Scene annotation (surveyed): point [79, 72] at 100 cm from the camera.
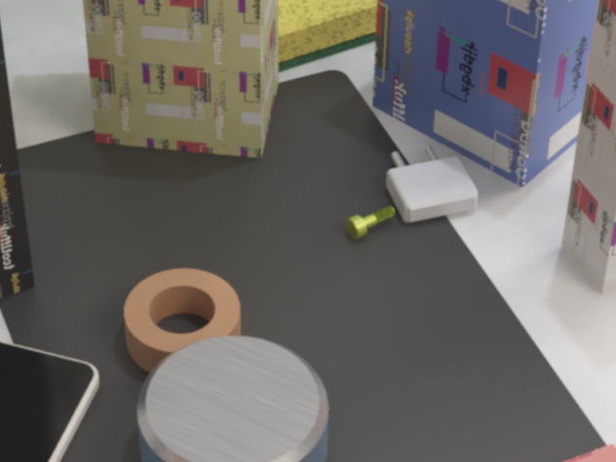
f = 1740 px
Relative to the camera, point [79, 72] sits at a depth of 100 cm.
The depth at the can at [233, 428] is 76.3 cm.
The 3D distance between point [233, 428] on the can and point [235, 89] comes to 22.1 cm.
